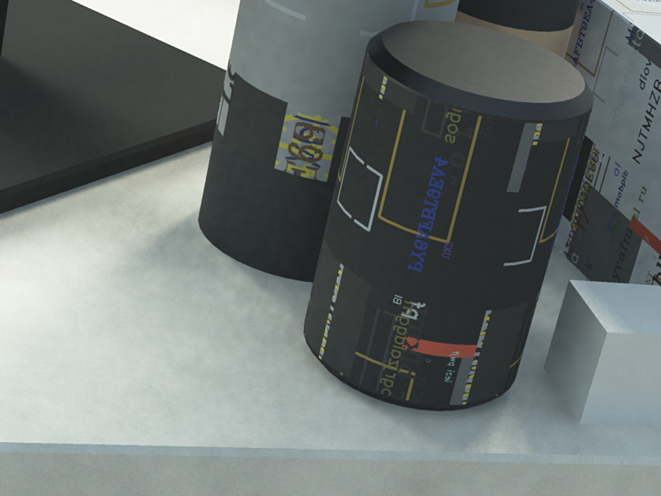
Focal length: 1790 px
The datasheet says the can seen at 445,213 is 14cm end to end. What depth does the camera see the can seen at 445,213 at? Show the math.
True span = 14.0 cm (your figure)
Edge pixels: (397, 405), (491, 29)
Span in pixels = sqrt((491 - 397)^2 + (405 - 29)^2) = 388 px
Depth = focal length * true span / span in pixels = 1790 * 14.0 / 388 = 64.6 cm
